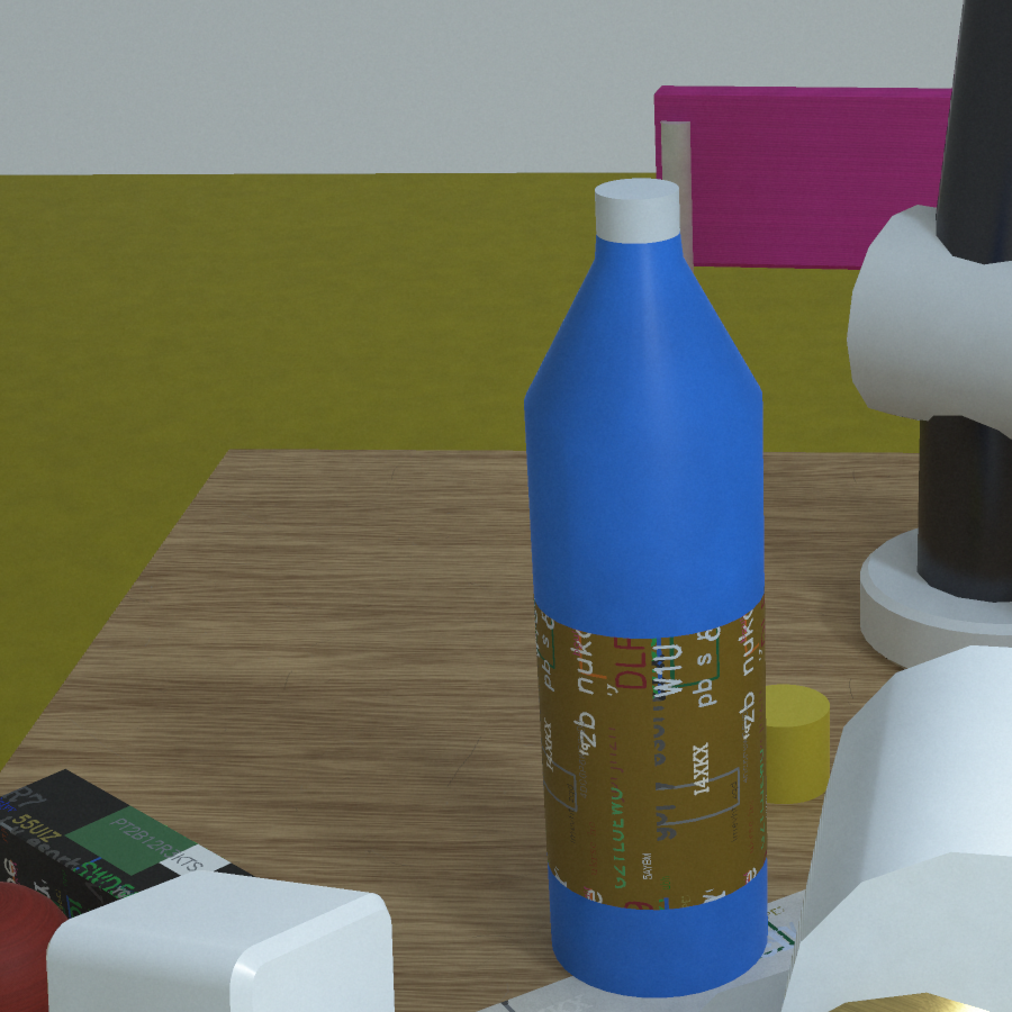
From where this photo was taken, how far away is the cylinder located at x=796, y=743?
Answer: 102.8 centimetres.
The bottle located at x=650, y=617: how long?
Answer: Around 31.6 centimetres long.
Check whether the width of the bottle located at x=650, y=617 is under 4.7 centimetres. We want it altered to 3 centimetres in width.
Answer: No.
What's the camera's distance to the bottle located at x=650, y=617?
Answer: The depth is 83.9 centimetres.
